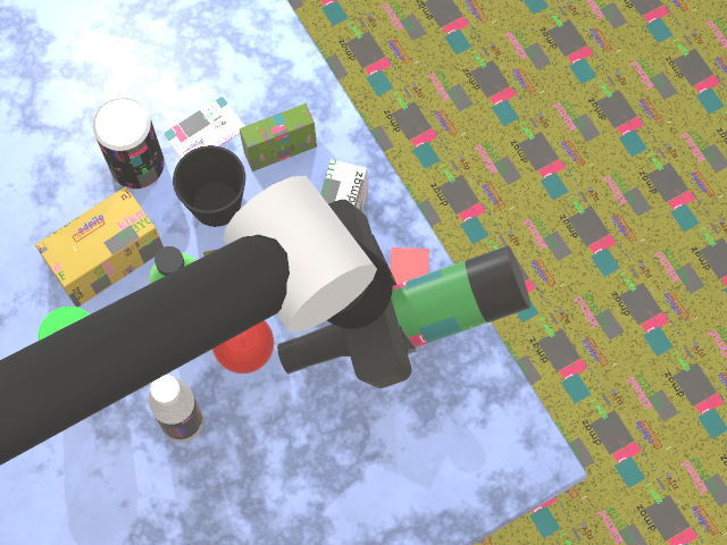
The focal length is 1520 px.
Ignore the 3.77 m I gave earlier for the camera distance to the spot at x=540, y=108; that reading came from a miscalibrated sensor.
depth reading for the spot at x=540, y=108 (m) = 2.9
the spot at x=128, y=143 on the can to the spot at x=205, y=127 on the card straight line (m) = 0.16
